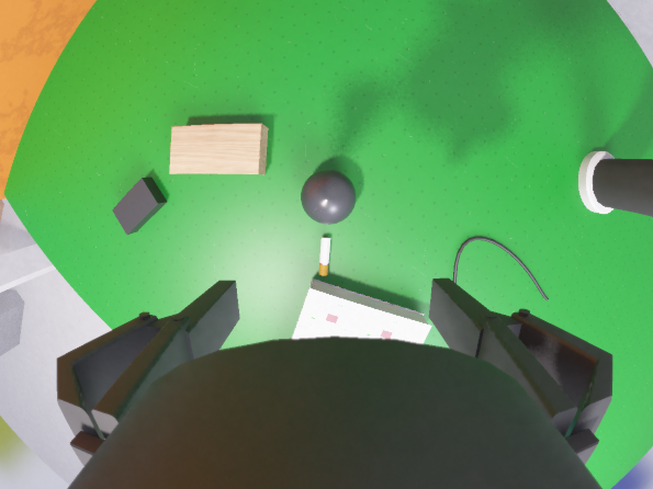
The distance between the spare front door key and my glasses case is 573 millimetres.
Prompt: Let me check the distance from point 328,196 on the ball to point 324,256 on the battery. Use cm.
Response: Close to 8.3 centimeters.

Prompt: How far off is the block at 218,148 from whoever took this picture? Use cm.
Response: That's 29.9 centimeters.

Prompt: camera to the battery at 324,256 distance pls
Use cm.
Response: It's 34.4 centimeters away.

